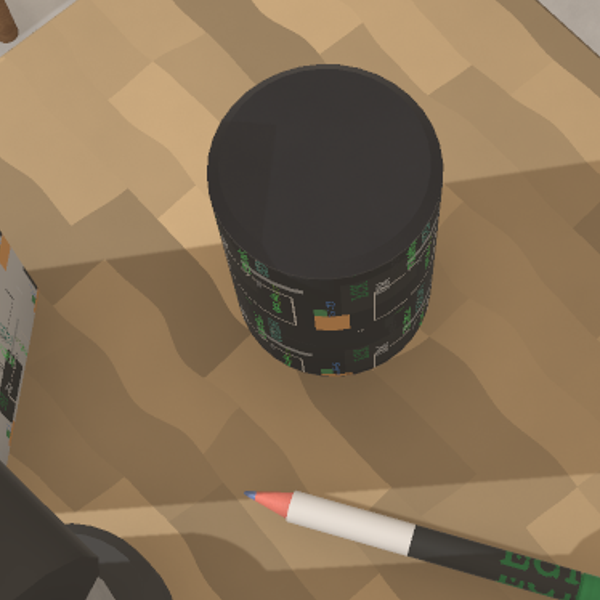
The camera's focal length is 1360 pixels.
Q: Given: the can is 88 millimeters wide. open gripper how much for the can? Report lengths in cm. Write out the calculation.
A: True size ≈ 8.8 cm (given)
No estimate is needed, so the answer is 8.8 cm.
